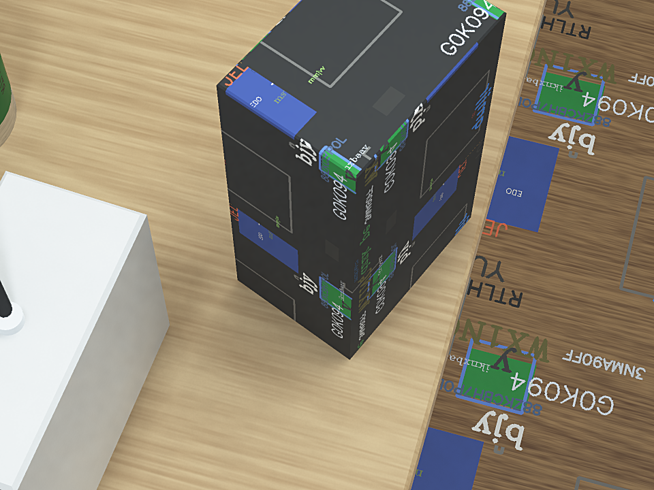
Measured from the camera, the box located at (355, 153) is 558 millimetres away.
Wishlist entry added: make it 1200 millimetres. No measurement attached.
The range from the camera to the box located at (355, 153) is 558 millimetres.
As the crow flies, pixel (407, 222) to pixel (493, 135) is 132 millimetres.
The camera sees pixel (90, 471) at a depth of 647 millimetres.
